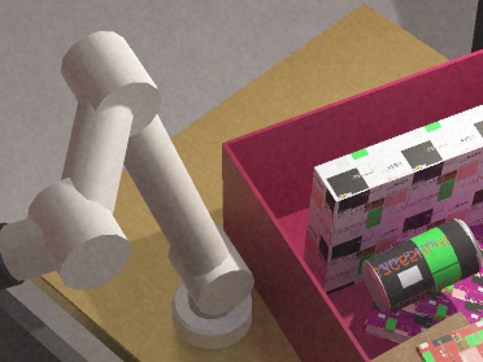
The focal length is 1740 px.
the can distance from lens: 1.9m
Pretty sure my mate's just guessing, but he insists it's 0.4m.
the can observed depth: 1.9m
